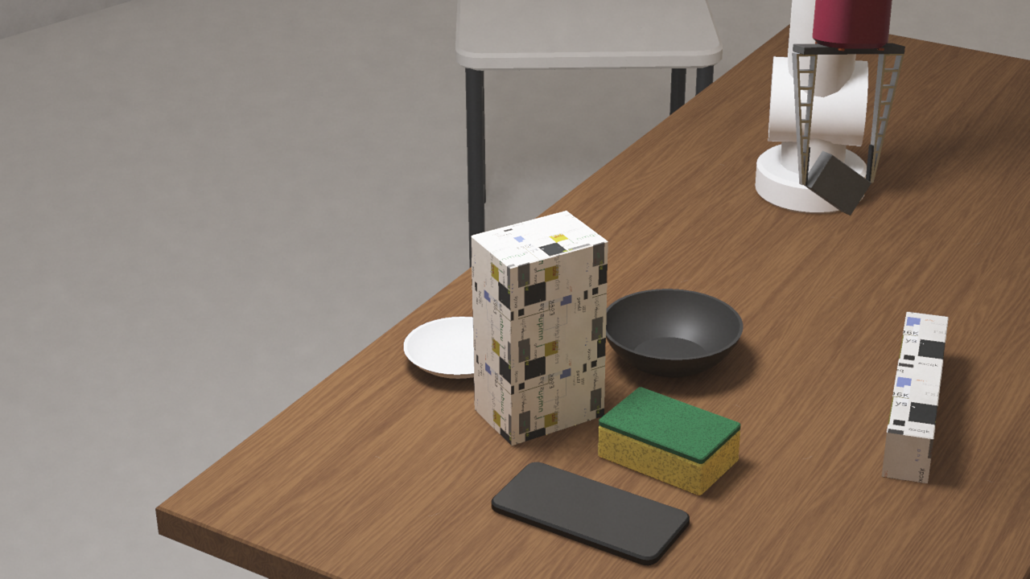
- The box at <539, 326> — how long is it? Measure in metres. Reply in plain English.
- The span of the box at <539, 326> along its longest direction is 0.19 m.
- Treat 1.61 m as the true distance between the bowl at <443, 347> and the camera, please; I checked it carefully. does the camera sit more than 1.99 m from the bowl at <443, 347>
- Nope
